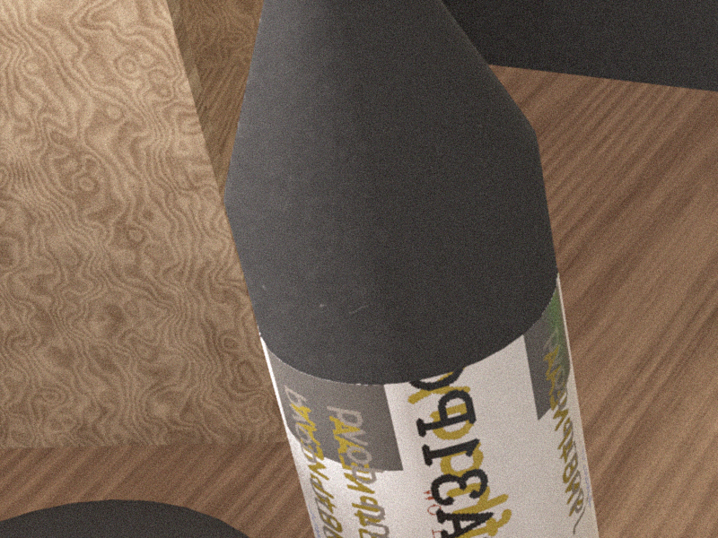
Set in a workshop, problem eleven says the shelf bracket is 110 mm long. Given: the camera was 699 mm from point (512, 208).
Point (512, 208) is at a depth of 699 mm.
